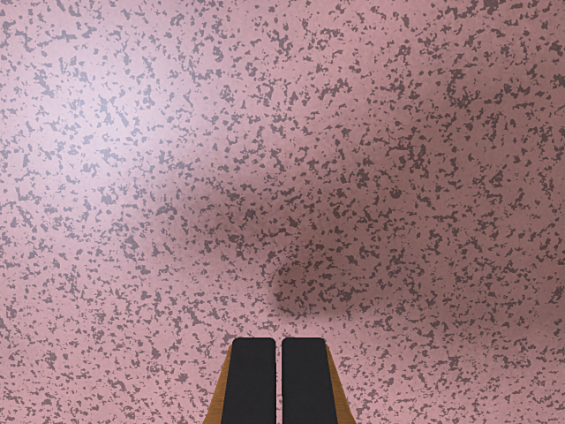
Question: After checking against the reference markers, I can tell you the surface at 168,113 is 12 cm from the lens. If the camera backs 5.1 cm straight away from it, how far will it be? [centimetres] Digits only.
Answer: 17.1

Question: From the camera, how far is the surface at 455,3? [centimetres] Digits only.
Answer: 11.3

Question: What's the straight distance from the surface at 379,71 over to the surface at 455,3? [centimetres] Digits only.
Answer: 2

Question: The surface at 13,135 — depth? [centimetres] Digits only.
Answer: 12.1

